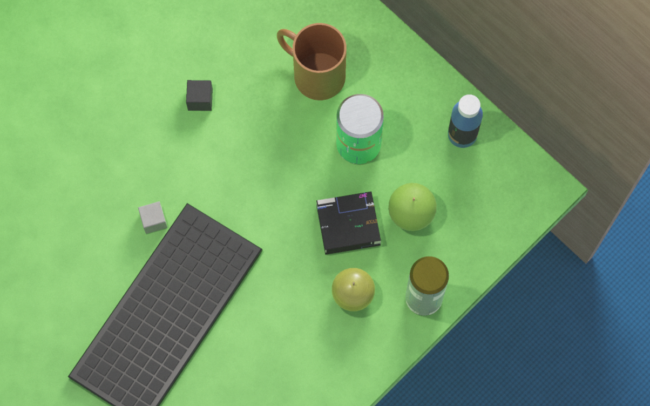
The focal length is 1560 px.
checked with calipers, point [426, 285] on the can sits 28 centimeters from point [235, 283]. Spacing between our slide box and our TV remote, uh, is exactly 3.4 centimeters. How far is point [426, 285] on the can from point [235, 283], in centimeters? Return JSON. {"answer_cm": 28}
